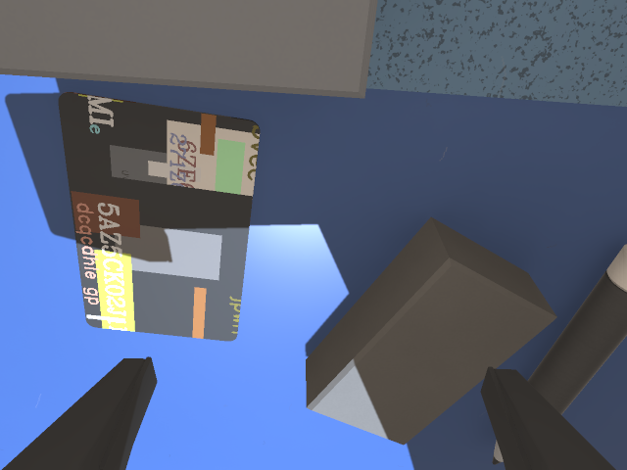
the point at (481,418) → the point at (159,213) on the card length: 6 inches
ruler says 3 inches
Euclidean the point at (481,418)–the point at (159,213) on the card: 3 inches
